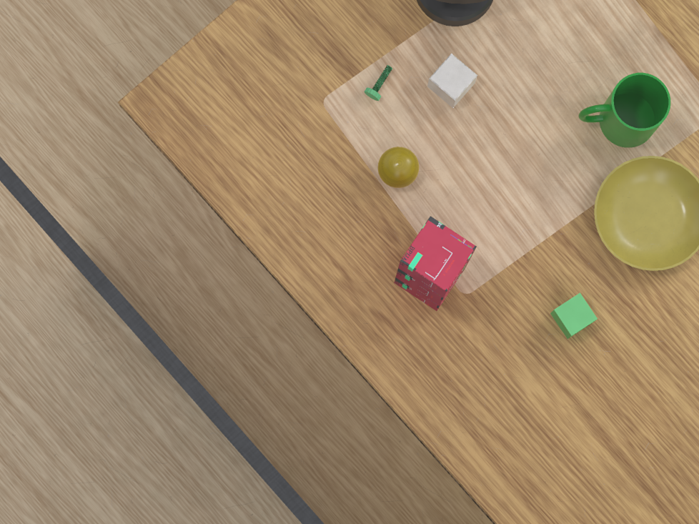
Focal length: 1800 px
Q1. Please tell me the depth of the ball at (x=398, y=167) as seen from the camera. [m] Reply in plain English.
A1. The ball at (x=398, y=167) has a depth from the camera of 2.44 meters.

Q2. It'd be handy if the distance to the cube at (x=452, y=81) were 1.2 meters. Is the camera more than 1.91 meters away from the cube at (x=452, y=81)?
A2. yes

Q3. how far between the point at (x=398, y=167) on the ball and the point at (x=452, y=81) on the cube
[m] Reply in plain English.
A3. Between the point at (x=398, y=167) on the ball and the point at (x=452, y=81) on the cube, the distance is 0.14 meters.

